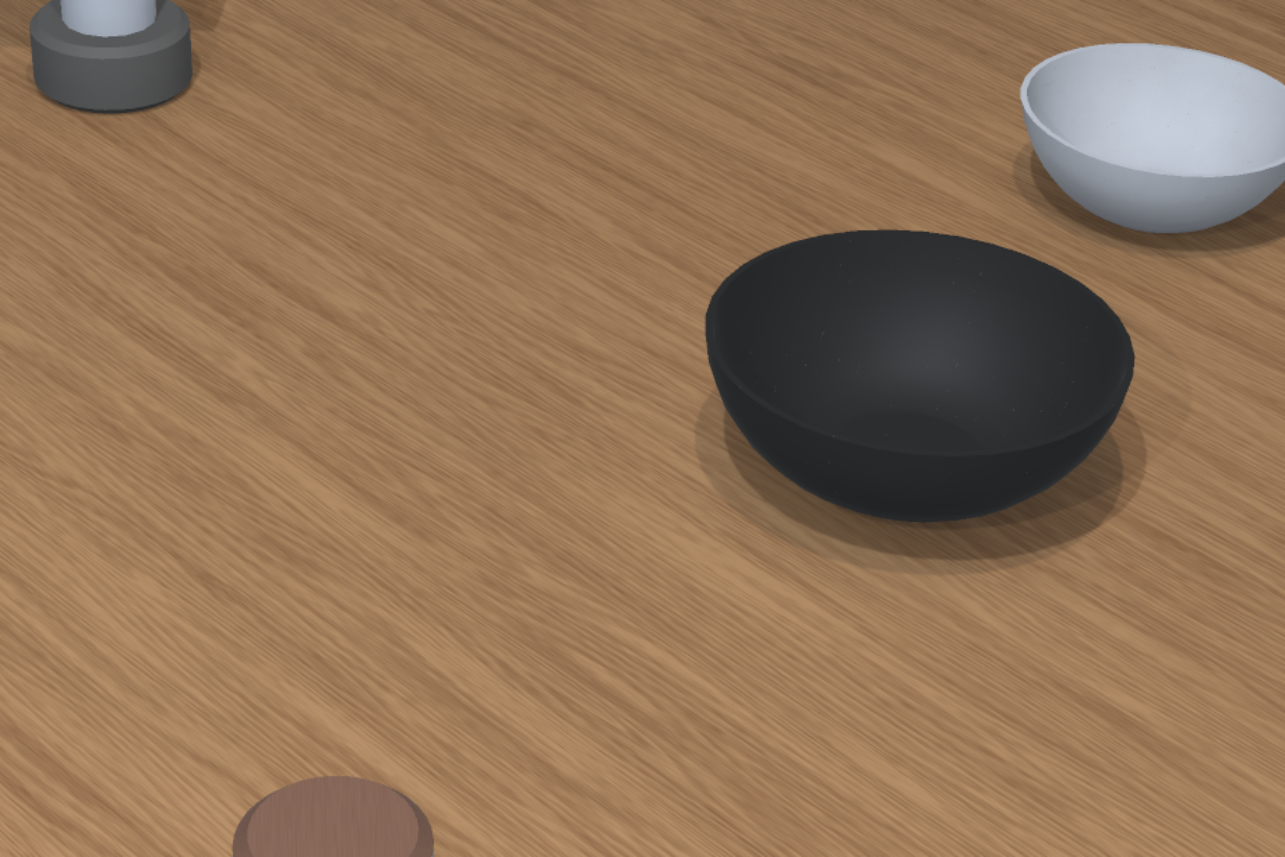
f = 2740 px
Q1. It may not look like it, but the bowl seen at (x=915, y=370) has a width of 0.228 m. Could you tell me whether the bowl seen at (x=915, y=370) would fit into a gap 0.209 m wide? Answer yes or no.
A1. no

